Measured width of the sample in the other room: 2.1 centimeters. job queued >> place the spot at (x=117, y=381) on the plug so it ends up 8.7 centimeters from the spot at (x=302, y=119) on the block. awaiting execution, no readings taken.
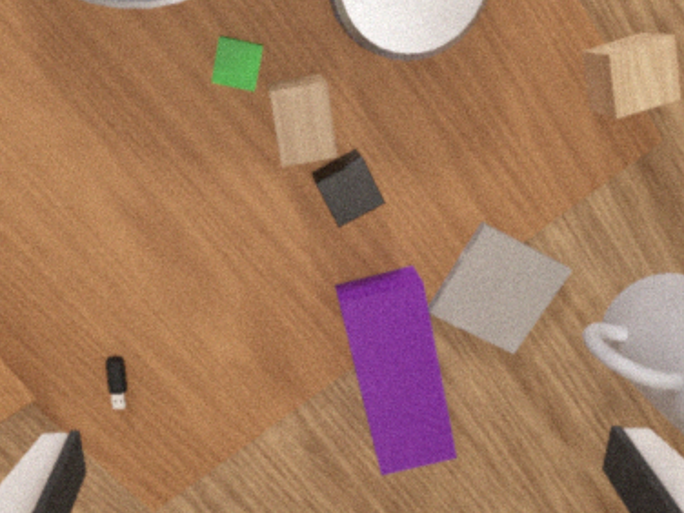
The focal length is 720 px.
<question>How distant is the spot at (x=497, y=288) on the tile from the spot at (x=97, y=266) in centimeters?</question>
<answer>25.8 centimeters</answer>
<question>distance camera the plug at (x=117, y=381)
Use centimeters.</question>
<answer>46.1 centimeters</answer>
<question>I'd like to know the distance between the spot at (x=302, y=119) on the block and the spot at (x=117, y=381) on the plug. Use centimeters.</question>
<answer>21.5 centimeters</answer>
